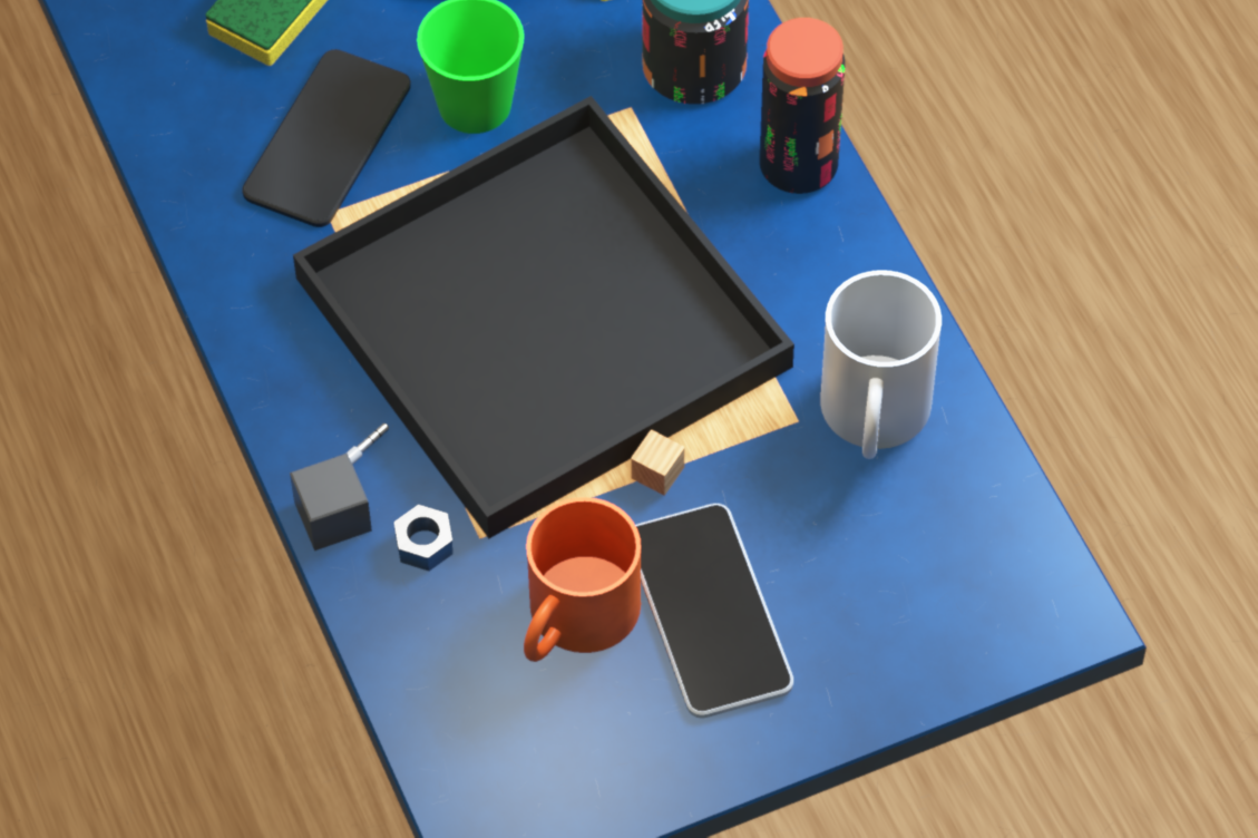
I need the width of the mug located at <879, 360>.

8 centimeters.

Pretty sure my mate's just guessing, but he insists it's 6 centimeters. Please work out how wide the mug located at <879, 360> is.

8 centimeters.

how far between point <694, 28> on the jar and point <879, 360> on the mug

29 centimeters.

